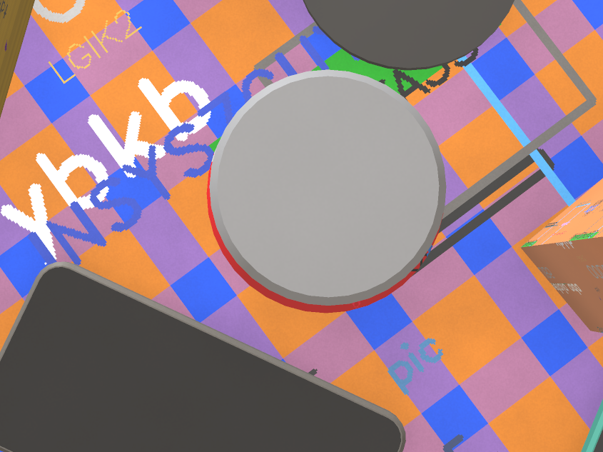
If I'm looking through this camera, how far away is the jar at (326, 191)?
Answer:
221 mm
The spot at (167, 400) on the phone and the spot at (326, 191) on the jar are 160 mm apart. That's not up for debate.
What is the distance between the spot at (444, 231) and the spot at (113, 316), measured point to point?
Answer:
131 mm
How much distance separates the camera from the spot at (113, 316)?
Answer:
357 mm
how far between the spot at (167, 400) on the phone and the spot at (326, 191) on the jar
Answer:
160 mm
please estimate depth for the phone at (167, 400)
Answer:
355 mm
